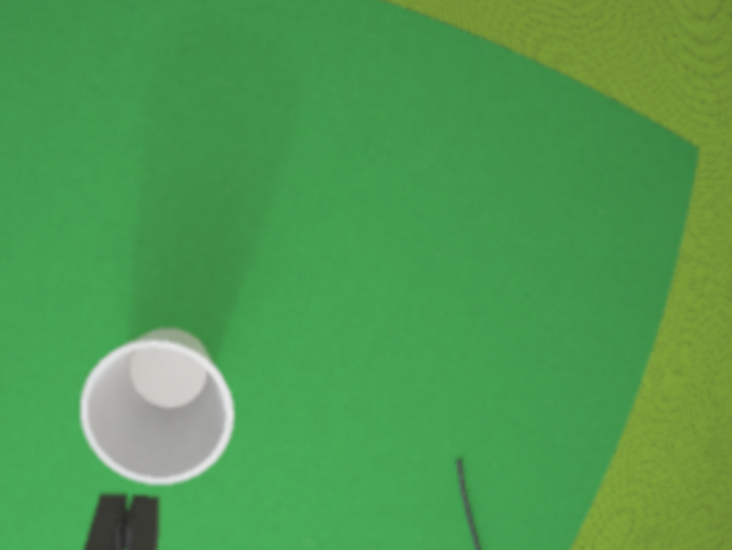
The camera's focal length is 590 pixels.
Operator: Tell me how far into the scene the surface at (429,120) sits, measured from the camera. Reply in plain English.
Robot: Roughly 0.436m from the viewpoint.
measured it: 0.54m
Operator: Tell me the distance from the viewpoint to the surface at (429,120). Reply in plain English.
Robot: According to the information above, 0.54m.
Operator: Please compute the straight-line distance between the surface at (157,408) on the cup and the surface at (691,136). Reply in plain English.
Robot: I get 2.141m.
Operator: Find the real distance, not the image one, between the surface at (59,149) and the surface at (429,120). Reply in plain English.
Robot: Straight line: 0.336m.
